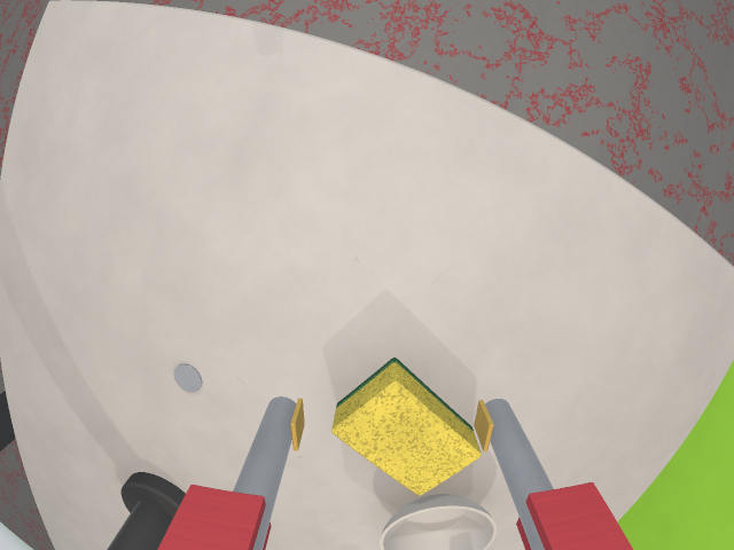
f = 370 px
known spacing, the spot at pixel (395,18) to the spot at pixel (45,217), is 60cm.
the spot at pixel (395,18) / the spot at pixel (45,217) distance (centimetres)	60
